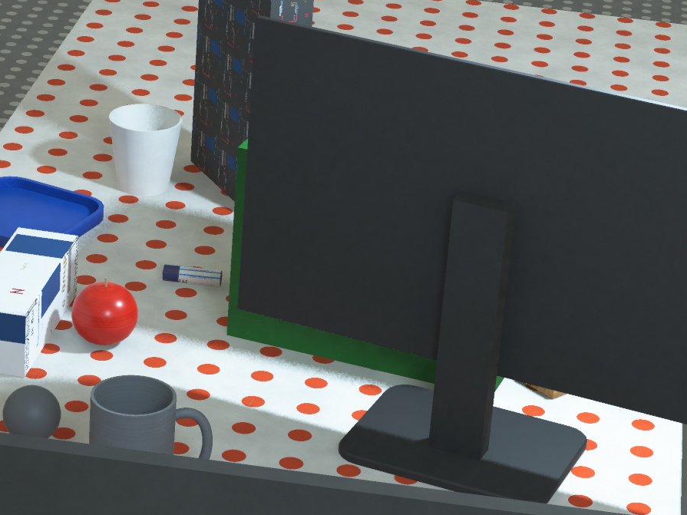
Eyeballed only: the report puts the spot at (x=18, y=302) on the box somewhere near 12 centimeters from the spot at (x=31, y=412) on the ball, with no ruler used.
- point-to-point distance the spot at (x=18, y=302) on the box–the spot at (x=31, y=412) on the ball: 18 centimeters
